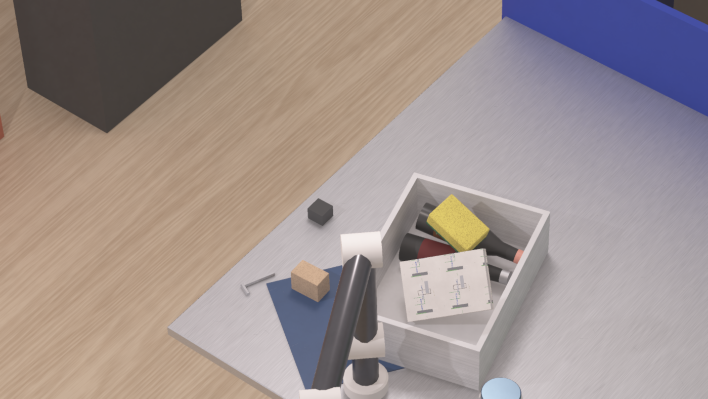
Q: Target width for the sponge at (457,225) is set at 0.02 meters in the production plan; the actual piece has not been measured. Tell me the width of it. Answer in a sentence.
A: Edge to edge, the sponge at (457,225) spans 0.08 meters.
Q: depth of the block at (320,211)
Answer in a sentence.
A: The distance between the lens and the block at (320,211) is 5 meters.
